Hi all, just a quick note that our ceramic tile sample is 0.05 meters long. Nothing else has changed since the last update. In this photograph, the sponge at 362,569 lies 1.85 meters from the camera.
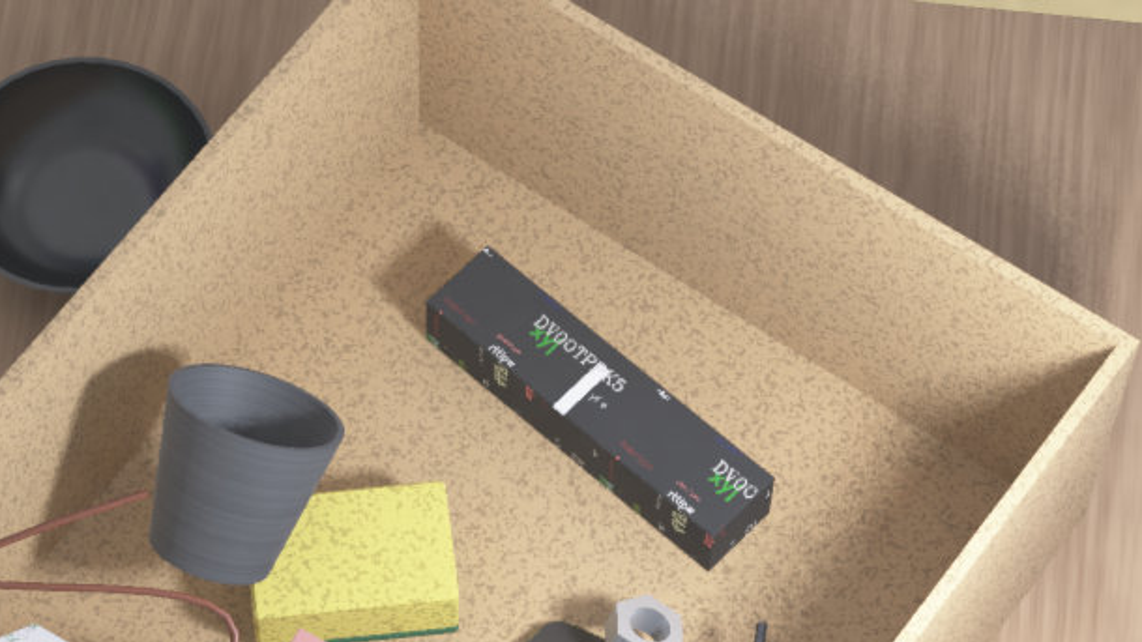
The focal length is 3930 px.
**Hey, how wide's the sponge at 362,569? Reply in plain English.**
The physical width of the sponge at 362,569 comes out to 0.09 meters.

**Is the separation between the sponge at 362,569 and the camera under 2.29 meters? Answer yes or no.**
Yes.

